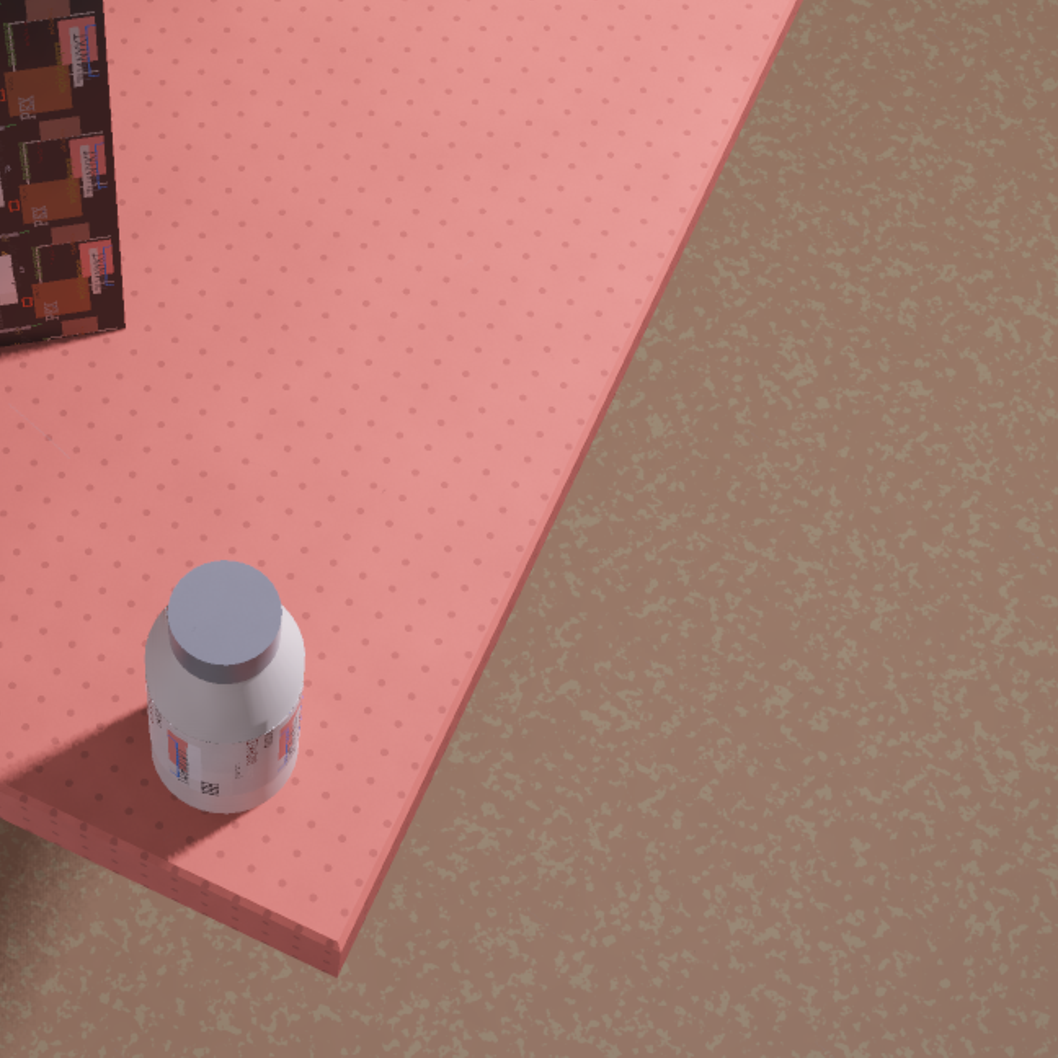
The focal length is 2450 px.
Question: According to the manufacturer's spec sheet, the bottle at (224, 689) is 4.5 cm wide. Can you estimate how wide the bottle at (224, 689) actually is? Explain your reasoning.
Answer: True size ≈ 4.5 cm (as stated)
So the width is 4.5 cm.
